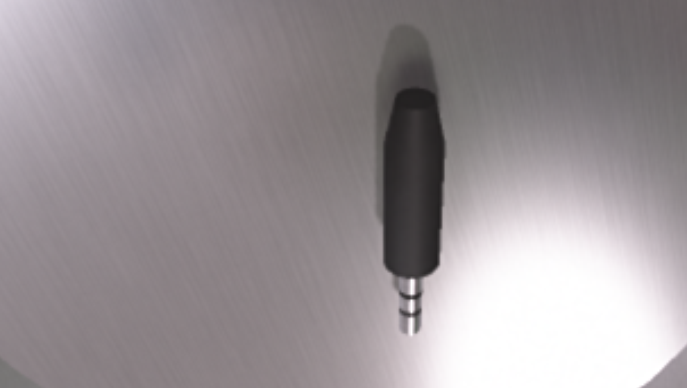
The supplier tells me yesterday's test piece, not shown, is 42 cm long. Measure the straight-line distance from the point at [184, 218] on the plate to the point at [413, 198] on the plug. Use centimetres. 3.6 cm.
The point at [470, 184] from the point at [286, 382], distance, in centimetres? 5.1 cm.
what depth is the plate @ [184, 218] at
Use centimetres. 16.5 cm.
